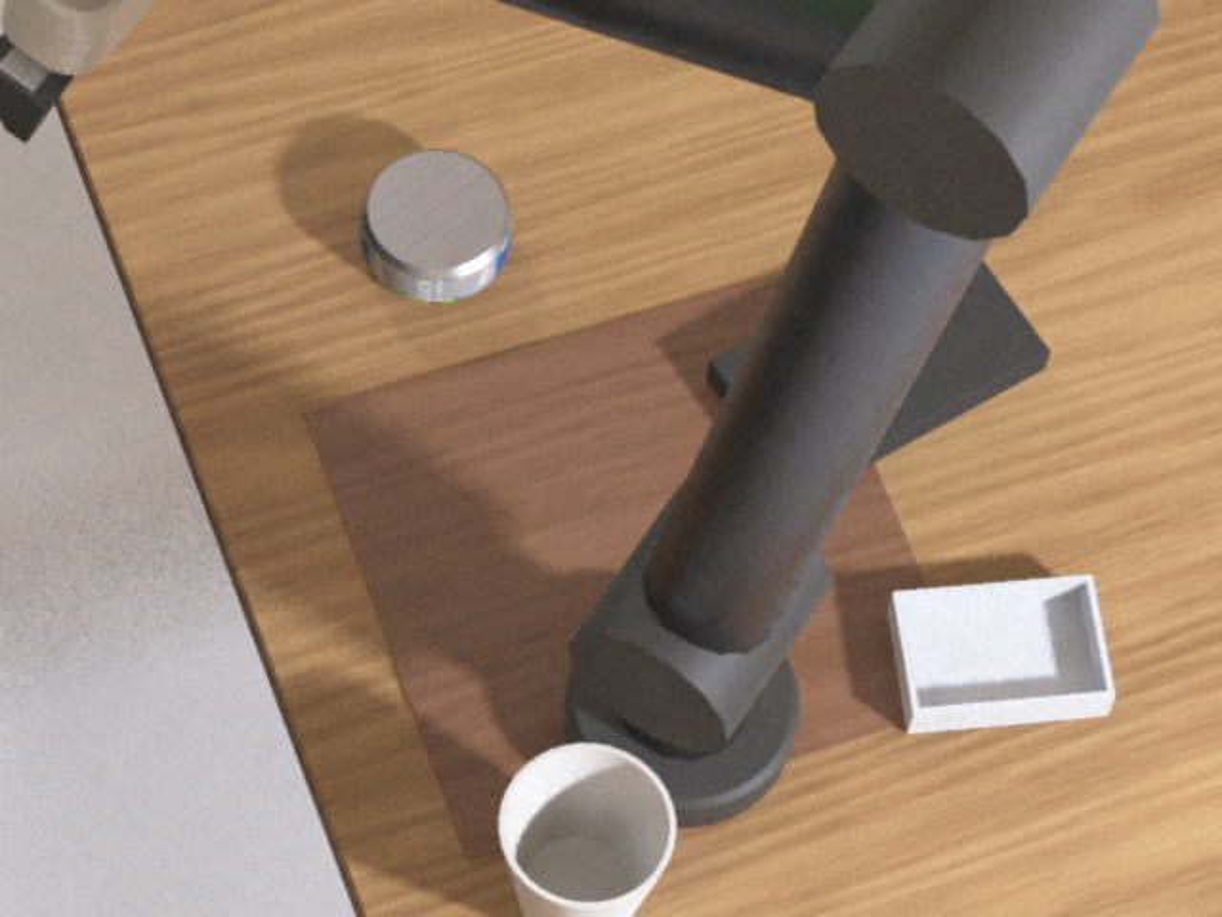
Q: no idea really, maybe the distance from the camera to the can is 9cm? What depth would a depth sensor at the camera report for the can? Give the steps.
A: Actual span: about 8.3 cm
Endpoints: (361, 226), (510, 226)
Apparent span = 510 - 361 = 149 px
Focal length: about 4290 px
Depth = focal length * actual span / apparent span = 4290 * 8.3 / 149 = 239.0 cm
